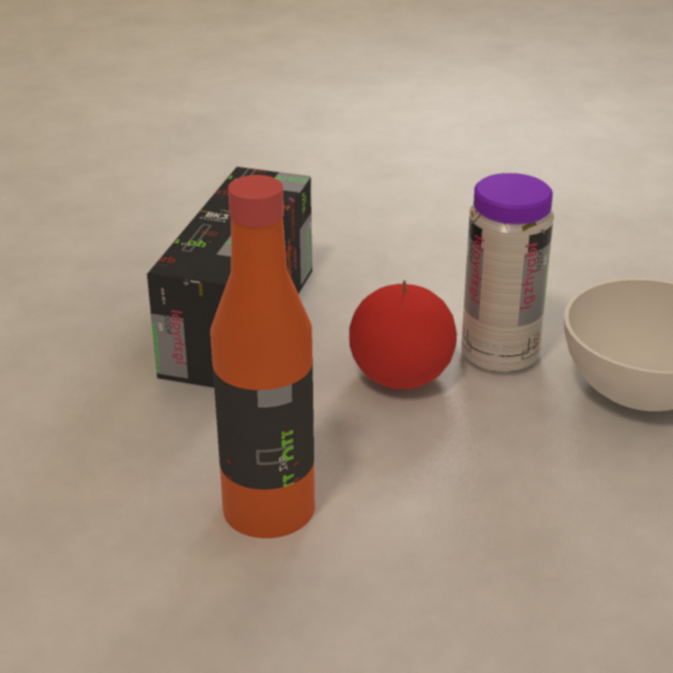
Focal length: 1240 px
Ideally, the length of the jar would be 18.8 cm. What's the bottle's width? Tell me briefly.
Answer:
For the bottle, the width is 5.8 cm.
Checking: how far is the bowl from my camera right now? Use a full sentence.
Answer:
The z-distance from the camera to the bowl is 96.4 cm.
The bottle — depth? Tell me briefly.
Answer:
The depth at the bottle is 71.6 cm.
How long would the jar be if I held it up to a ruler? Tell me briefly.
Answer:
The longest visible dimension of the jar is 14.9 cm.
